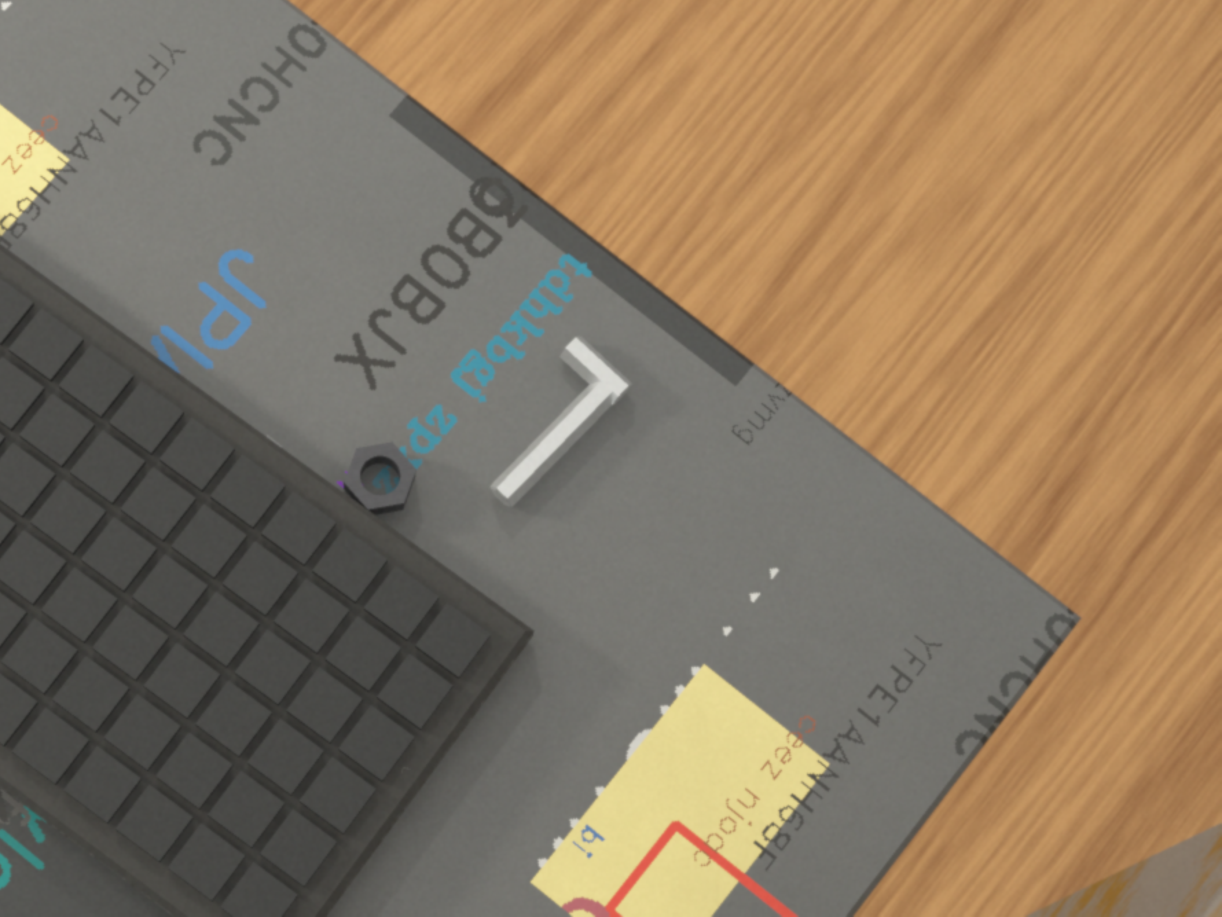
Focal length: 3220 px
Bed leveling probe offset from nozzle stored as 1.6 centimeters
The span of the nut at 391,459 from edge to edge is 1.9 centimeters.
